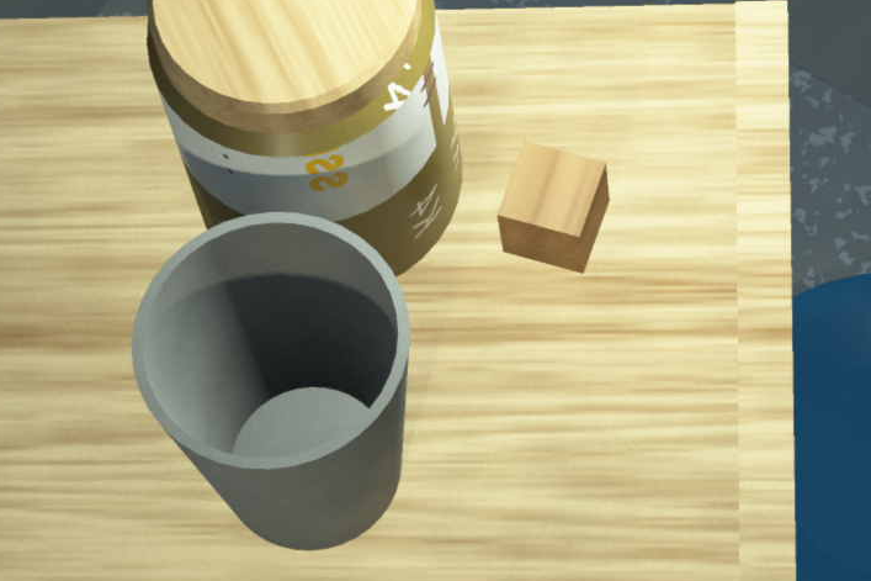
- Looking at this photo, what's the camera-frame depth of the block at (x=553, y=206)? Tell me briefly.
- Close to 91 cm.
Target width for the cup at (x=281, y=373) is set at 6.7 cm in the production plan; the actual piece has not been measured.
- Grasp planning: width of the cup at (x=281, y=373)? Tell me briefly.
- The cup at (x=281, y=373): about 6.8 cm.
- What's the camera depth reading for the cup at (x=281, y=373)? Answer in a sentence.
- The cup at (x=281, y=373) sits about 91 cm away.
